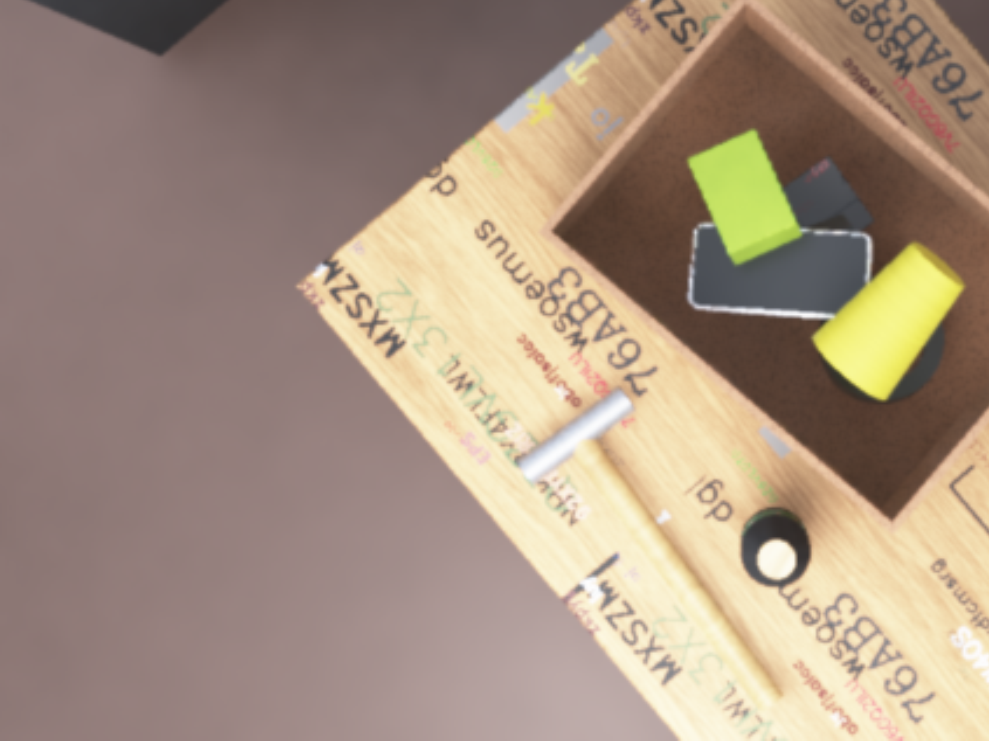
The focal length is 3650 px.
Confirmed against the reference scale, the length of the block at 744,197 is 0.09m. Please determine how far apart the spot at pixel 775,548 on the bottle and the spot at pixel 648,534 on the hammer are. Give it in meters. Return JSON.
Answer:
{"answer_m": 0.22}
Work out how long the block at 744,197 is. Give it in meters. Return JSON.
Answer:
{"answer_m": 0.09}
